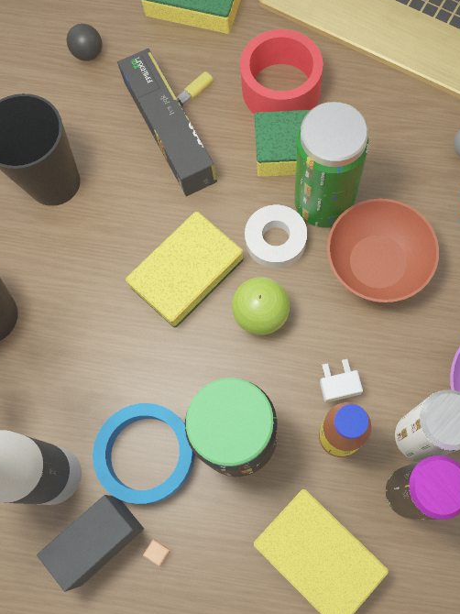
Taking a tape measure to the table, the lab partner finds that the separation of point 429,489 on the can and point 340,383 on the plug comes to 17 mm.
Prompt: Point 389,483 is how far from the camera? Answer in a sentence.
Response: It's 63.1 cm away.

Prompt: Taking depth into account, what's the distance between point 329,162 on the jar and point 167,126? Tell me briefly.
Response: Somewhere around 23.1 cm.

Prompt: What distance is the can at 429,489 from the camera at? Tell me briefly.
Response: Close to 52.5 cm.

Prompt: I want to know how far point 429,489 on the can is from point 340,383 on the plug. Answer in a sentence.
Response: 17 mm can't be right. It looks like about 17.2 cm.

